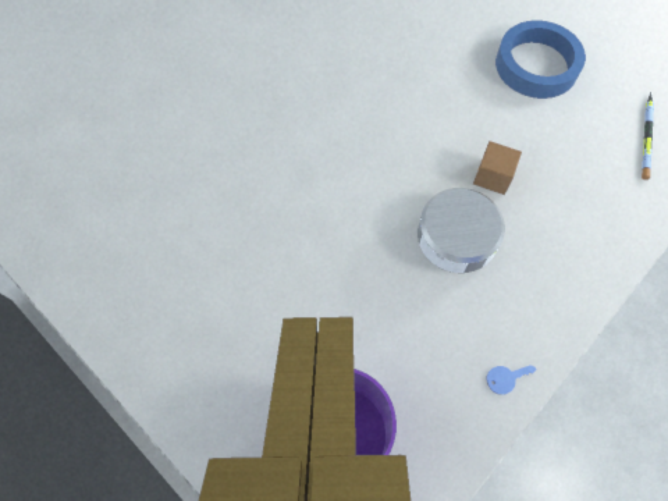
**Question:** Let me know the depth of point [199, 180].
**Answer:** 61 cm.

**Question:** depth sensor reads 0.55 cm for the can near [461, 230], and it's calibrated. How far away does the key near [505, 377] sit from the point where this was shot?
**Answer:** 51 cm.

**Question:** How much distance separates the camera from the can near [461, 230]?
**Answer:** About 54 cm, going by the photo. Is 0.55 cm a typo?

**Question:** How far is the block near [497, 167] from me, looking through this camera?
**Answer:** 57 cm.

